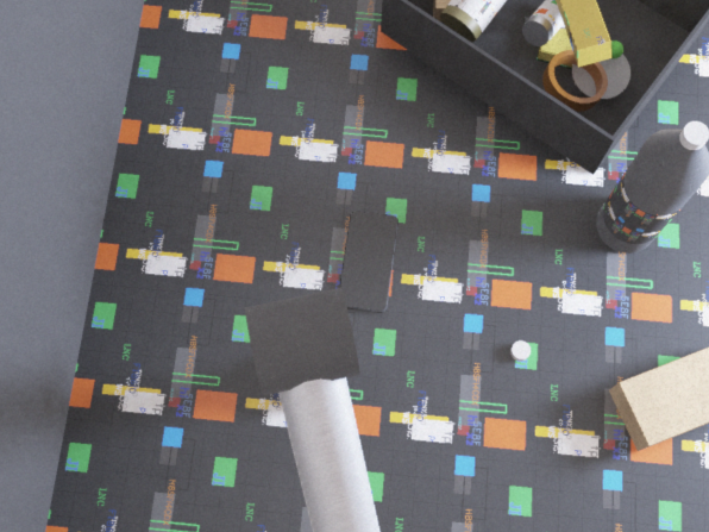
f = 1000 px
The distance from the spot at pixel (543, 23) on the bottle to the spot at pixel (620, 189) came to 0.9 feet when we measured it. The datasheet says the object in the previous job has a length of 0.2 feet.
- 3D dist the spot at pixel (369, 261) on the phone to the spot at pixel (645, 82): 1.6 feet
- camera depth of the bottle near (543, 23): 4.6 feet
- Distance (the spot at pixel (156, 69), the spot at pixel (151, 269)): 1 foot
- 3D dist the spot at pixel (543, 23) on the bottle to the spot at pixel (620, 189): 0.9 feet
